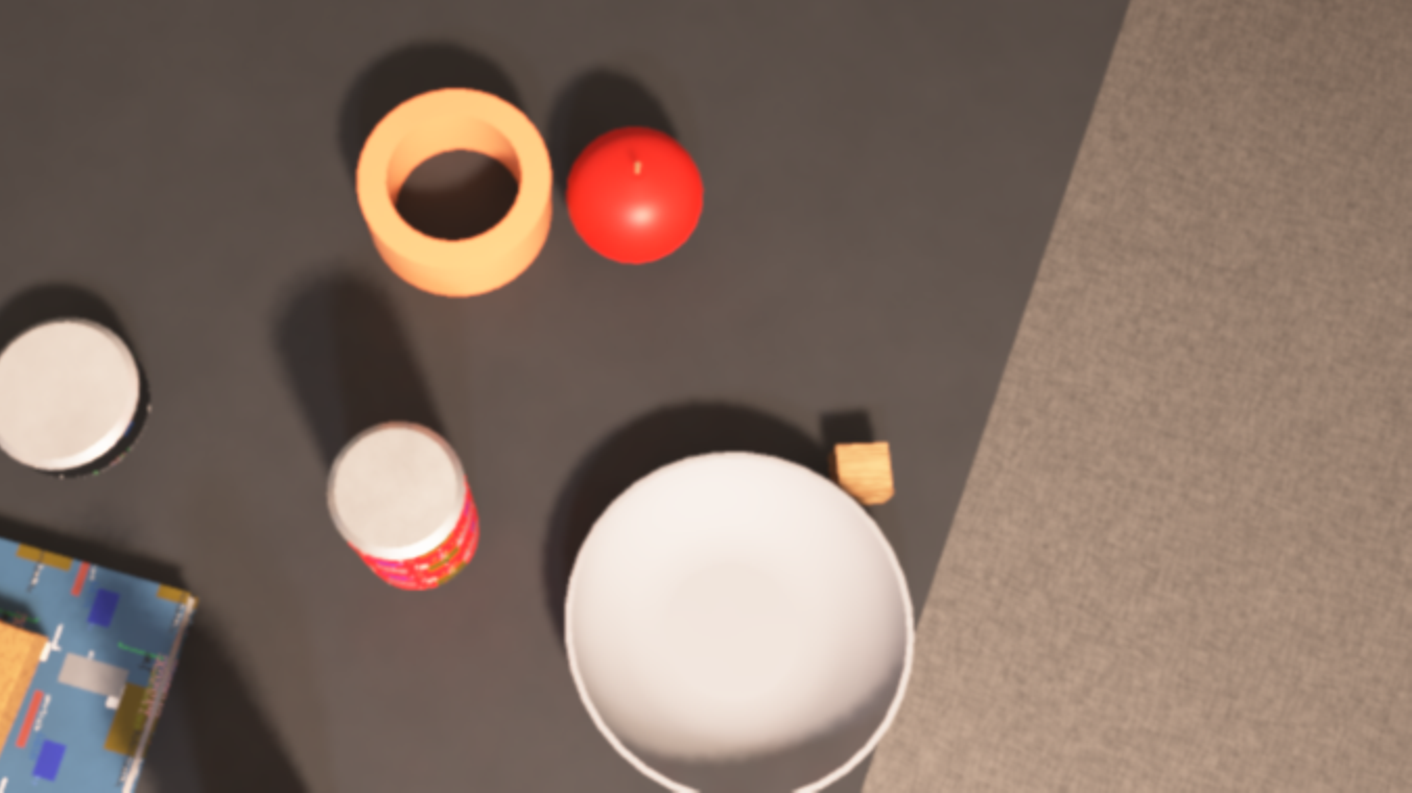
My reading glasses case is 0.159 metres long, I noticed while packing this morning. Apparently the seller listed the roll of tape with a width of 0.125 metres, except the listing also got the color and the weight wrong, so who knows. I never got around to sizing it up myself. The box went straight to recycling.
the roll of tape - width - 0.107 metres.
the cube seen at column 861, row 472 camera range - 0.834 metres.
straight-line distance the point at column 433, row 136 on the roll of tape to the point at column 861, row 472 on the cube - 0.306 metres.
